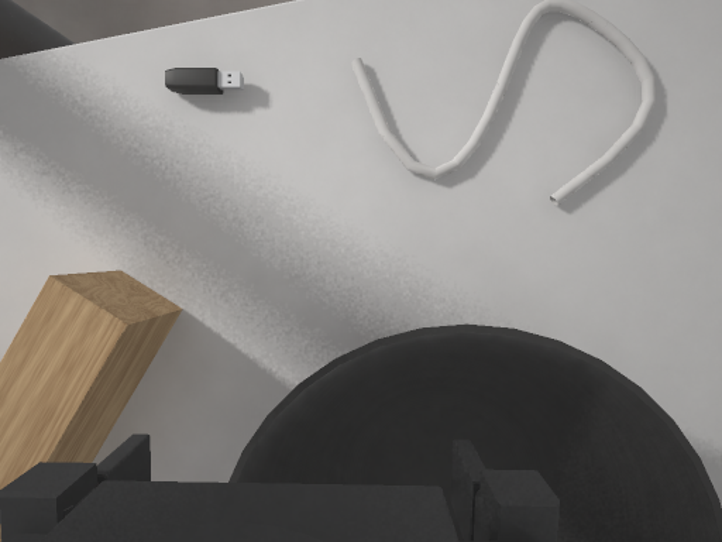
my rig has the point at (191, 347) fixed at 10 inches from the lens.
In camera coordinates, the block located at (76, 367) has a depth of 7.9 inches.
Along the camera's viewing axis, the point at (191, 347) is 10 inches out.
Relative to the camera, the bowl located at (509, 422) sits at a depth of 9.5 inches.
